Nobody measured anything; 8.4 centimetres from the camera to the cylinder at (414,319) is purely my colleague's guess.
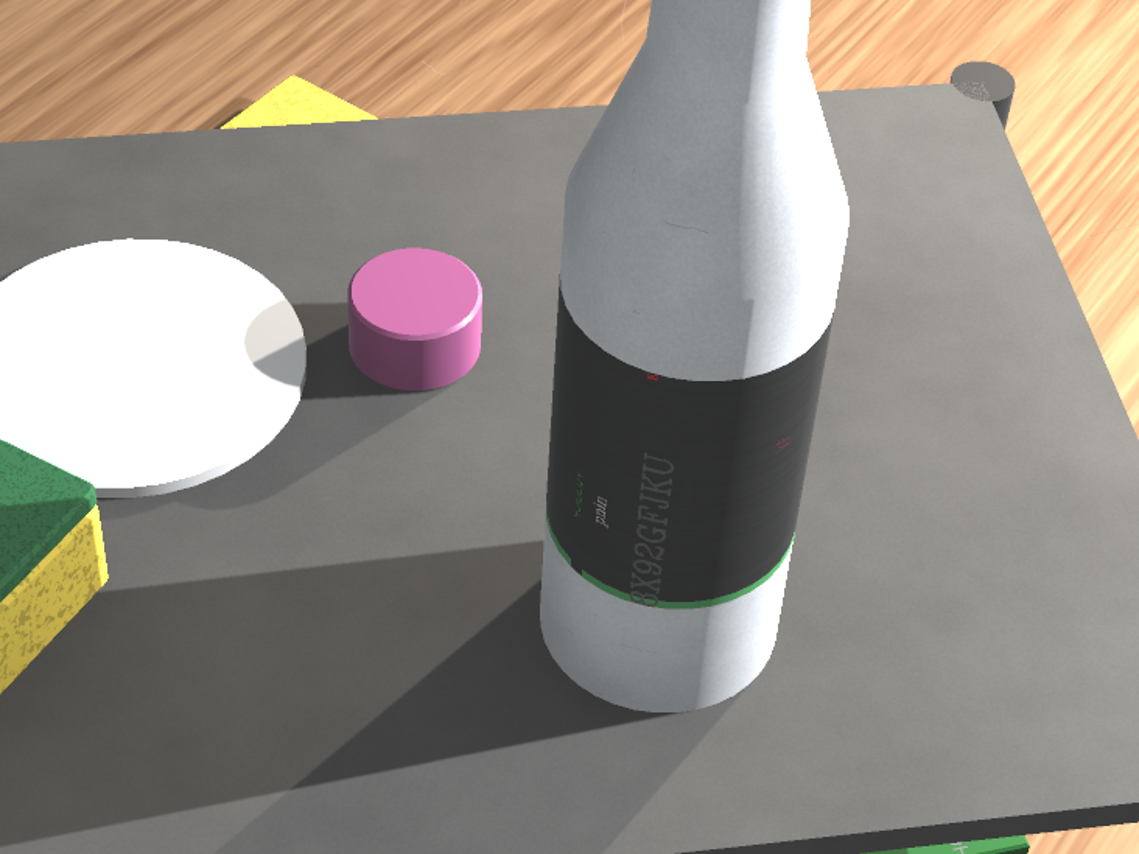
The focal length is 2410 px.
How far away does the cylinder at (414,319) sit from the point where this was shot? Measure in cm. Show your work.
Real size ≈ 3.5 cm
Edge pixels: (349, 319), (480, 319)
Apparent size = 480 − 349 = 131 px
Depth = focal length × real size ÷ apparent size = 2410 × 3.5 ÷ 131 = 64.4 cm
